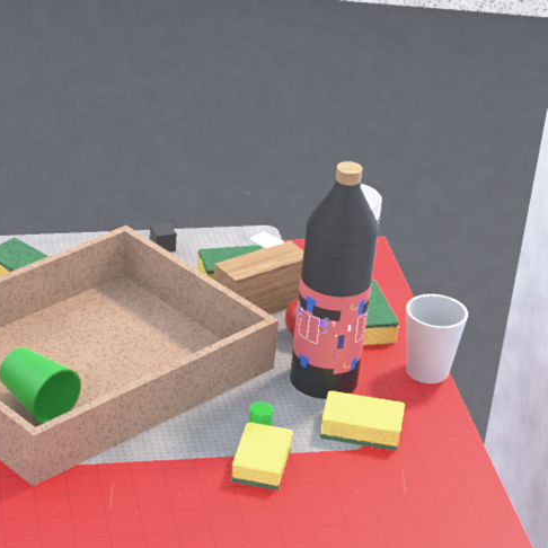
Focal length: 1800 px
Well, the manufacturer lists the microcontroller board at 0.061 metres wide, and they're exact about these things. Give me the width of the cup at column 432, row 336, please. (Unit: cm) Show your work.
Distance ≈ 229.1 cm
Opposite edges: (406, 338), (459, 338)
Apparent size = 459 - 406 = 53 px
Real size = distance · apparent size / focal length = 229.1 · 53 / 1800 = 6.7 cm
